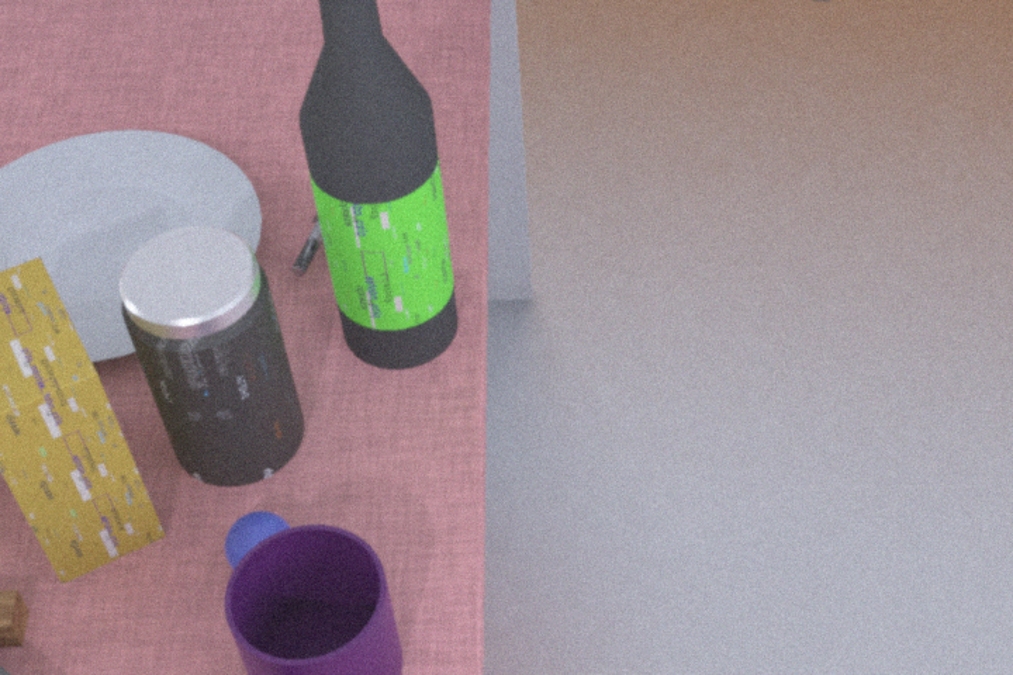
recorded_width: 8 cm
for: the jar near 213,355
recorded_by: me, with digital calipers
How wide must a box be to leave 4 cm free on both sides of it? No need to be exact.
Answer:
16 cm
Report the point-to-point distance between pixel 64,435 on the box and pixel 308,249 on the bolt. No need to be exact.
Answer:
28 cm
